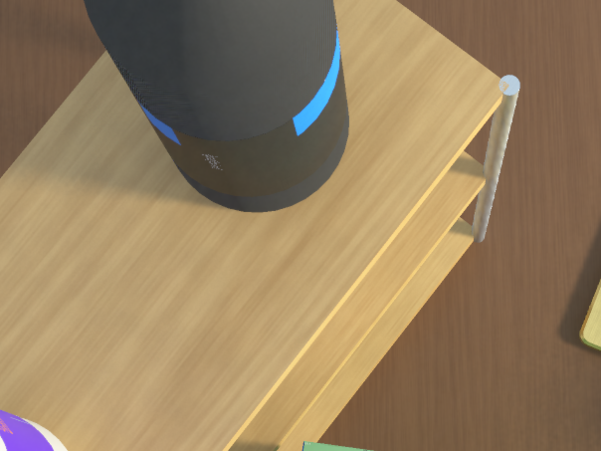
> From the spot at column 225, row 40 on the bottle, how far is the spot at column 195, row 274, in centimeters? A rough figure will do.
26 cm
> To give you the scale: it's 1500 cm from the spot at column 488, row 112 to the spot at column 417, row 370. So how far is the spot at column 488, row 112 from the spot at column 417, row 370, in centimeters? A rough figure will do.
That 1500 cm doesn't fit this picture. I'd estimate 44 cm.
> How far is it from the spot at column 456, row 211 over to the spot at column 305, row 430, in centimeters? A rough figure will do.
25 cm
